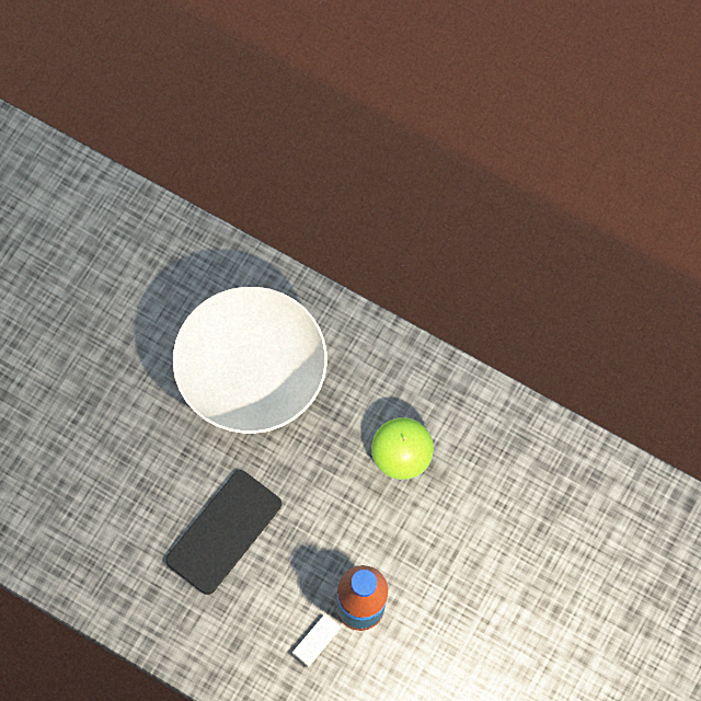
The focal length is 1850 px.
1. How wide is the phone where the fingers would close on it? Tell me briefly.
Something like 0.07 m.
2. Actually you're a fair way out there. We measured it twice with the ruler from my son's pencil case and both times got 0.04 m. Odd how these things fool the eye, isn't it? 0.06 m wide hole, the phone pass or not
yep
